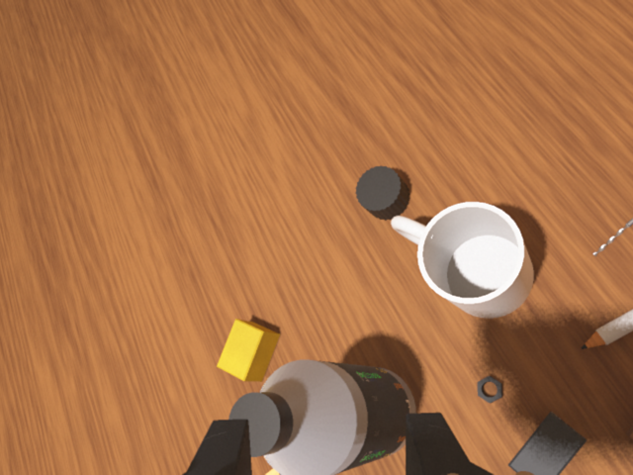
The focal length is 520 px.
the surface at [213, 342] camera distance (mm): 485
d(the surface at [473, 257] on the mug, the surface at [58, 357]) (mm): 450
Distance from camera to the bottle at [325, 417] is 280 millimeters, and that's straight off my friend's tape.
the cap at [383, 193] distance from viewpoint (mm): 423
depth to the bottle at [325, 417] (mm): 280
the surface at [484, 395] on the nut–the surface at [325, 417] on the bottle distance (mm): 145
